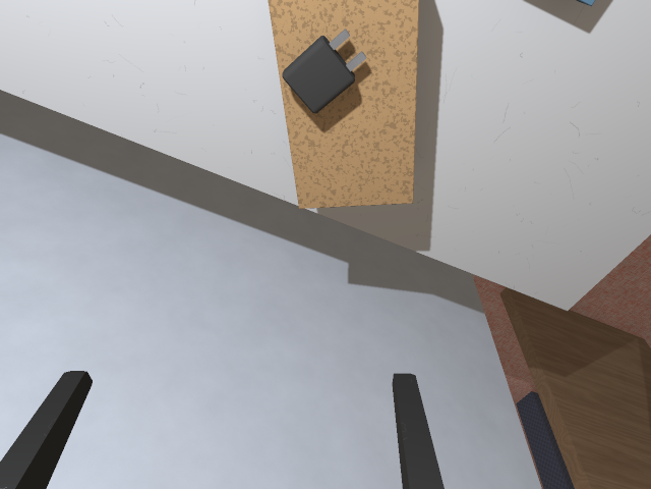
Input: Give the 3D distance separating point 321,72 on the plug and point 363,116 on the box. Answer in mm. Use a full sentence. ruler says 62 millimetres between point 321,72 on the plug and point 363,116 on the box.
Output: A string stretched from point 321,72 on the plug to point 363,116 on the box would measure 62 millimetres.
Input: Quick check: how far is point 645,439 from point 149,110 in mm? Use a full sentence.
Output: The direct distance between point 645,439 and point 149,110 works out to 1695 millimetres.
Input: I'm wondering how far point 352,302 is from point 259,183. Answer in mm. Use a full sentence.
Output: Between point 259,183 and point 352,302, the distance is 280 millimetres.
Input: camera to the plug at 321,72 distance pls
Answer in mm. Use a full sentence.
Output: The depth of the plug at 321,72 is 367 millimetres.
